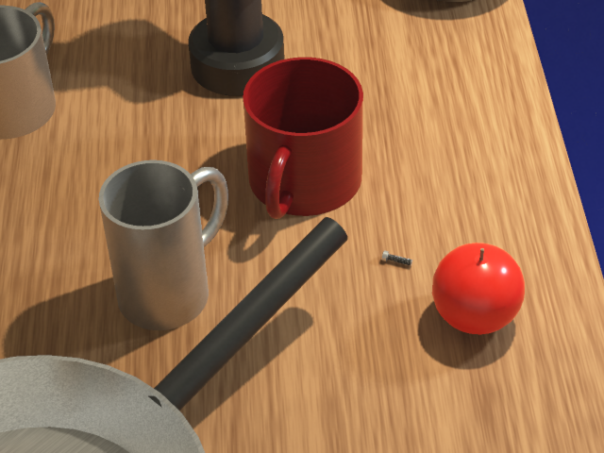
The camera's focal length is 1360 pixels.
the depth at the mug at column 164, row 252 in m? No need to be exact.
Approx. 0.89 m.

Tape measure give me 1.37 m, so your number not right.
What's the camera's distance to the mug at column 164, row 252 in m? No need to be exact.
1.37 m.

